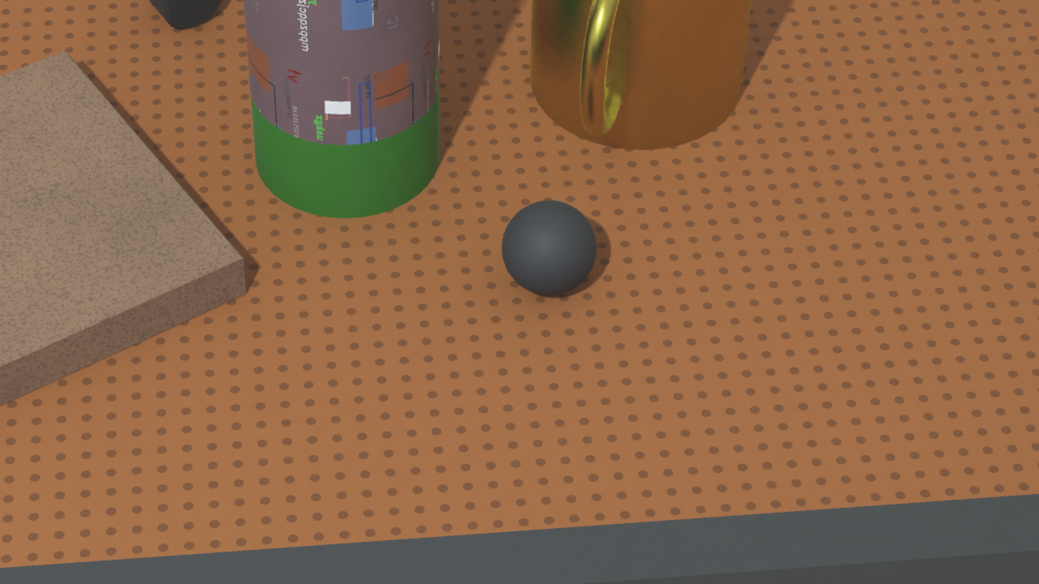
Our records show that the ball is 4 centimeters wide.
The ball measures 4 centimeters across.
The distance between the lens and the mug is 117 centimeters.
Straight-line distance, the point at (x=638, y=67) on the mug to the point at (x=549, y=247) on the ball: 11 centimeters.
